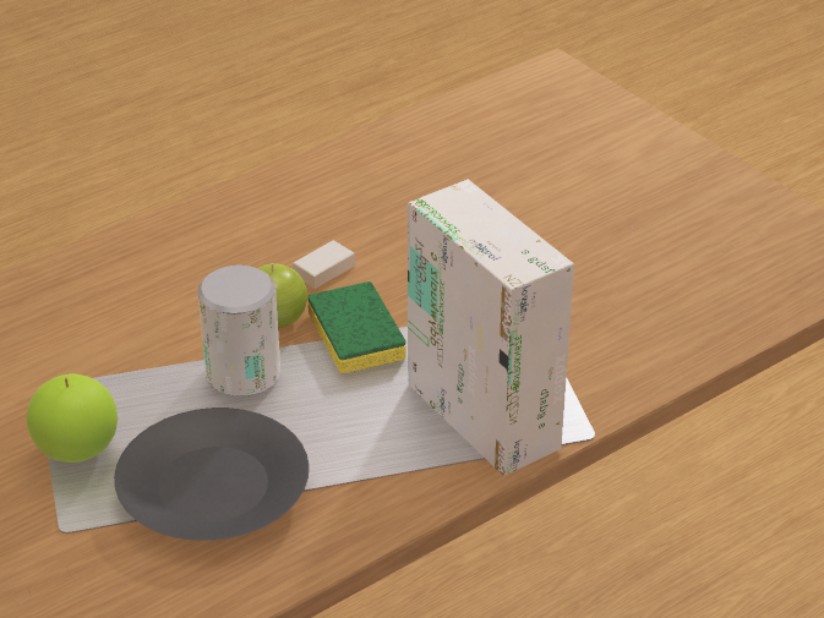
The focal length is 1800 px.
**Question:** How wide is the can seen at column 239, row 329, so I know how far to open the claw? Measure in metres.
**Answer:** 0.07

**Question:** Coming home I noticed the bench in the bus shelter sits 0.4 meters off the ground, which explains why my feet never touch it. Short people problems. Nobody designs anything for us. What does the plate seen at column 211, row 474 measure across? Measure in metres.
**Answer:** 0.18

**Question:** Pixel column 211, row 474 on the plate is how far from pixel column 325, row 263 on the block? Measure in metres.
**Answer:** 0.32

